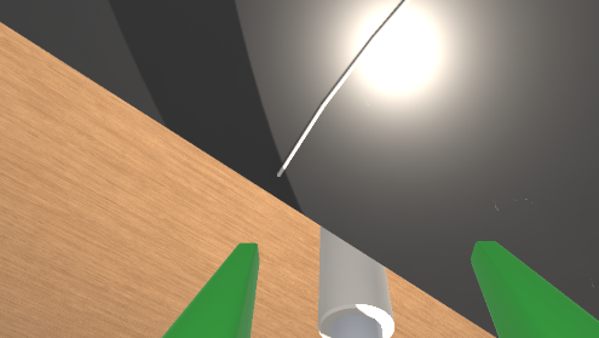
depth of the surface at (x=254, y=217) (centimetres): 140
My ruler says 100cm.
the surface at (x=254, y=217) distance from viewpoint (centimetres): 100
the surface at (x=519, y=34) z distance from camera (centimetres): 19
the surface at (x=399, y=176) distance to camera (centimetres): 24
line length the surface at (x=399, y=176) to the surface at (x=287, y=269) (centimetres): 92
